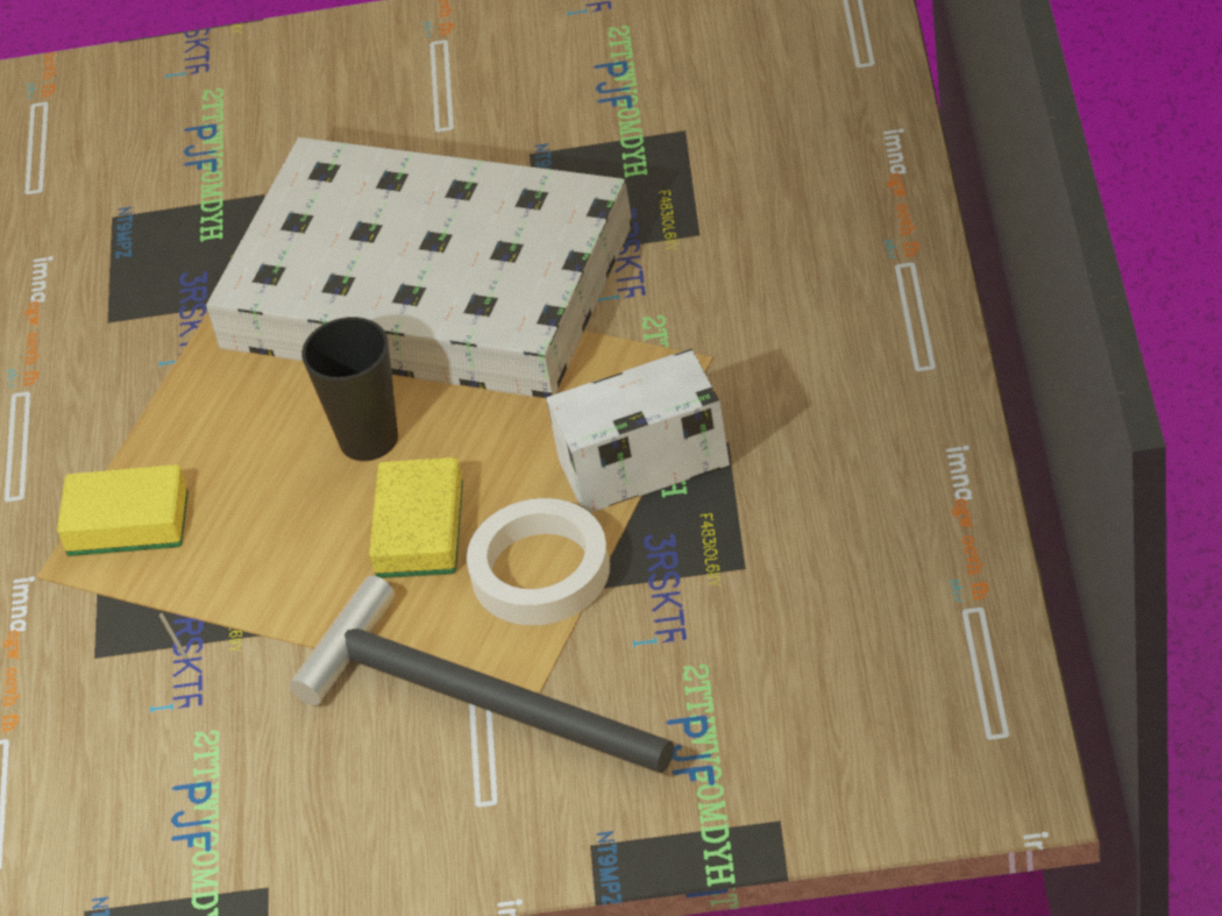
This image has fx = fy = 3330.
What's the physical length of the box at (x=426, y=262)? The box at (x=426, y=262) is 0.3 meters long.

0.3 meters

